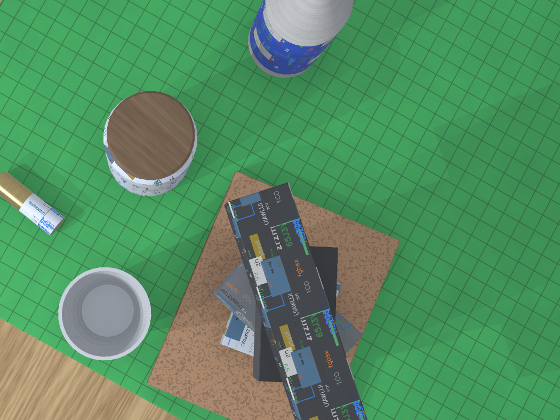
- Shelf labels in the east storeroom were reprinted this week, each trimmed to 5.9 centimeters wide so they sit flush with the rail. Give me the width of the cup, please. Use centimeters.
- 7.7 cm
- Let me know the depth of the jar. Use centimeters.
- 80.3 cm
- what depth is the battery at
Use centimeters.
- 90.9 cm
